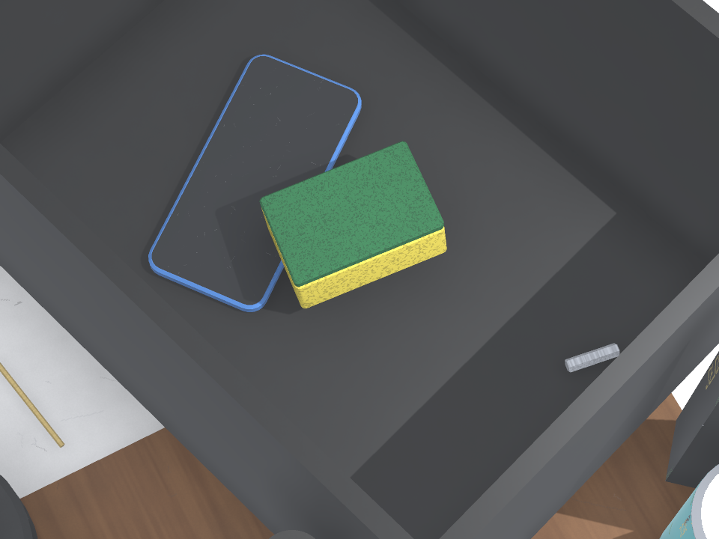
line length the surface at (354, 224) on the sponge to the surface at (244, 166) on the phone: 9.6 cm
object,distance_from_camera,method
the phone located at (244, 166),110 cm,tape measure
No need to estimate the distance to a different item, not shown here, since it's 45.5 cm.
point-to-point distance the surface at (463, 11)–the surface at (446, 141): 8 cm
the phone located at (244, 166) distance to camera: 110 cm
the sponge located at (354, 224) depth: 103.9 cm
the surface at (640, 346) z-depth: 83.8 cm
